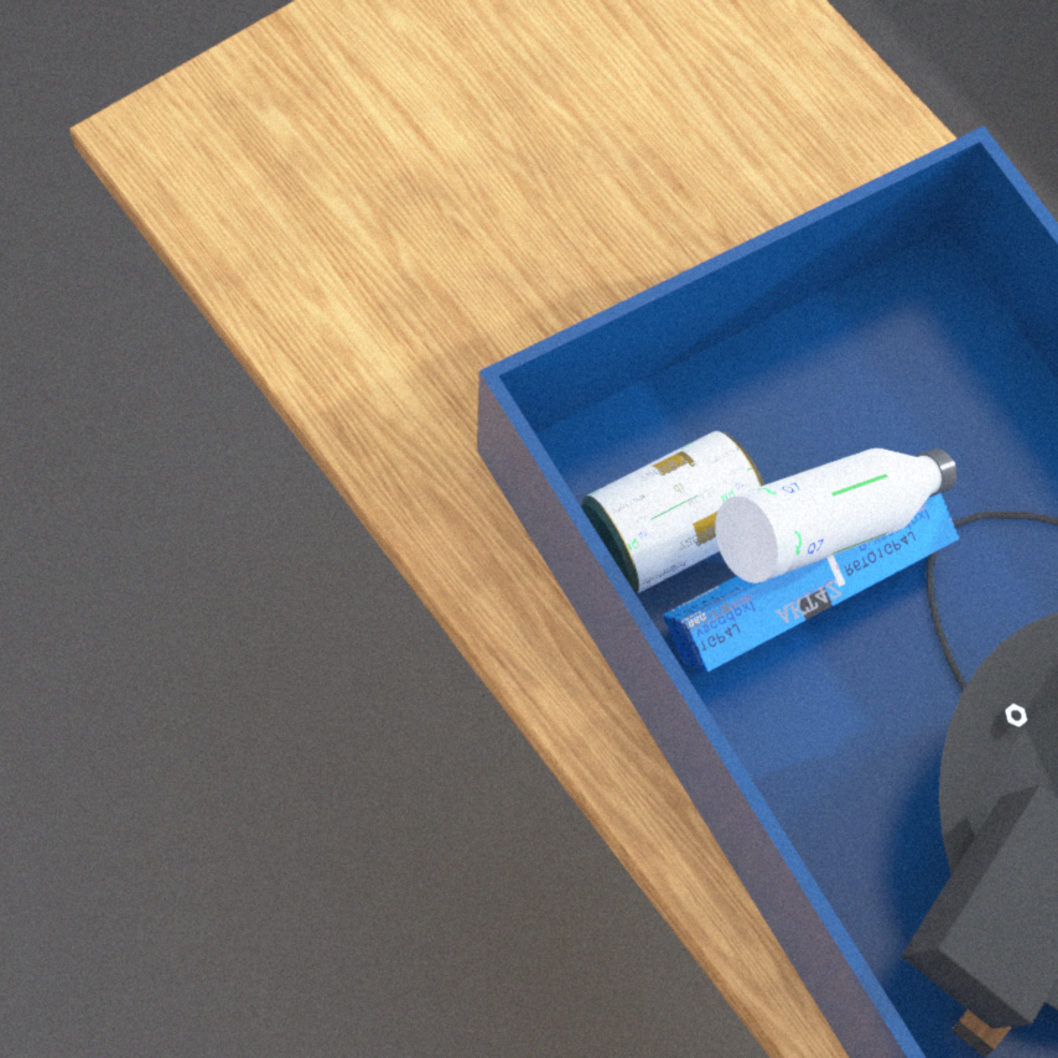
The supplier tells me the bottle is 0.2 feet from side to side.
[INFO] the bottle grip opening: 0.2 feet.
